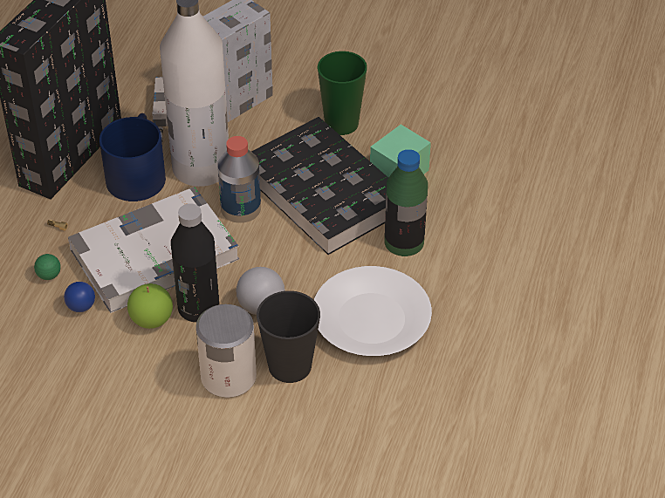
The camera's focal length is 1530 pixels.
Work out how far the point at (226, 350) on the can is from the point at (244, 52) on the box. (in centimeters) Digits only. 57
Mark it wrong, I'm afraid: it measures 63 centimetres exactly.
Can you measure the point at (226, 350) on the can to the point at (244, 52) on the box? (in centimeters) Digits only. 63
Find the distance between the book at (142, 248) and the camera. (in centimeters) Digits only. 240
